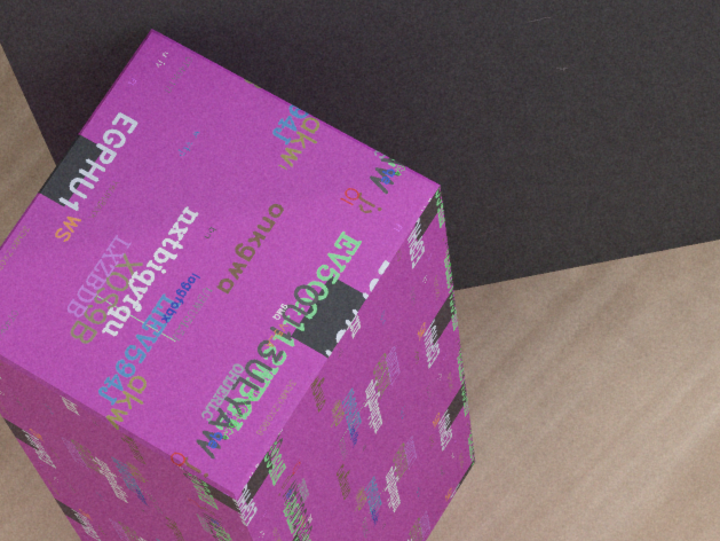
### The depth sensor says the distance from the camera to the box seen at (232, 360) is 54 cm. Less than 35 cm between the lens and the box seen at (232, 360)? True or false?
false

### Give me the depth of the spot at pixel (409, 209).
approximately 54.8 cm

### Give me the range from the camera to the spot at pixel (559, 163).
approximately 67.6 cm

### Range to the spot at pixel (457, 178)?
approximately 67.4 cm

